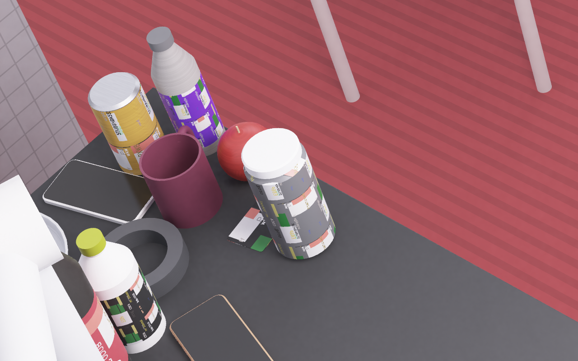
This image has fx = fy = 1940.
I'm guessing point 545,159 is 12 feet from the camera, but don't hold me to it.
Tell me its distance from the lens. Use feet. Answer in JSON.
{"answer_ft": 11.6}
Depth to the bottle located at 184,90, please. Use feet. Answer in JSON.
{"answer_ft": 7.5}
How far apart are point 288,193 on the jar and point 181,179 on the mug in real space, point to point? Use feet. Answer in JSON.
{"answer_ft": 0.6}
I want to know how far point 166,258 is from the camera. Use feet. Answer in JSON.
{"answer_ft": 7.4}
